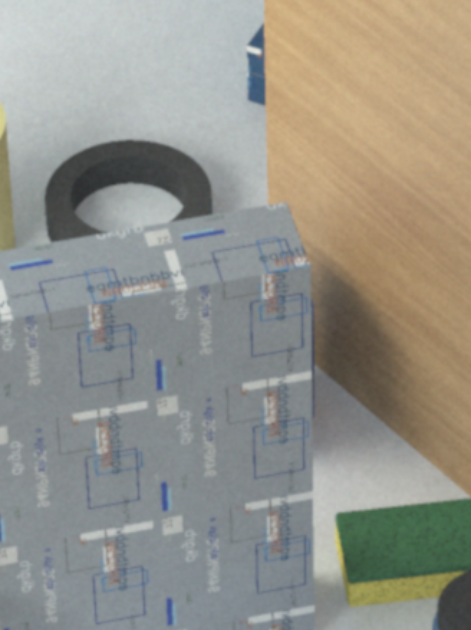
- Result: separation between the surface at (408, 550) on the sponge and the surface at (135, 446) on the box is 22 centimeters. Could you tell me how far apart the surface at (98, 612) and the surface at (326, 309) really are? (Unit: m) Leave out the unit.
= 0.27
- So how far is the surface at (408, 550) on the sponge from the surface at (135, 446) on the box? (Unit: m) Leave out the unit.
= 0.22
